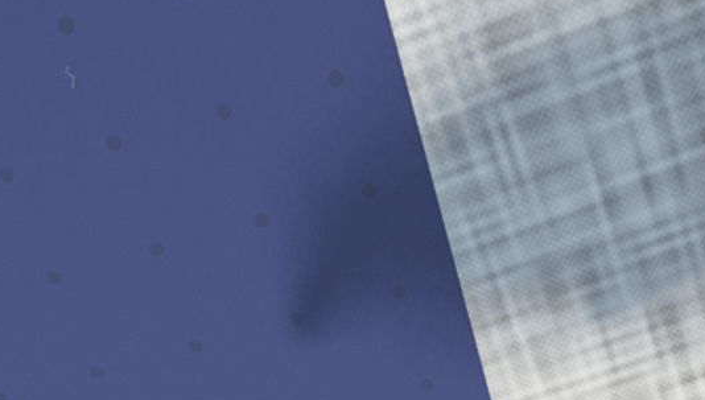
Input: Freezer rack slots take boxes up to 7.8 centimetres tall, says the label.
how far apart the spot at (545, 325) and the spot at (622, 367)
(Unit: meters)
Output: 0.024 m.
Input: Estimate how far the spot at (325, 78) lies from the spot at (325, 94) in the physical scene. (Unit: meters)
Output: 0.003 m.
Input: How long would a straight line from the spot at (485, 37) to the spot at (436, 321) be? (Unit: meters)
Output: 0.069 m.
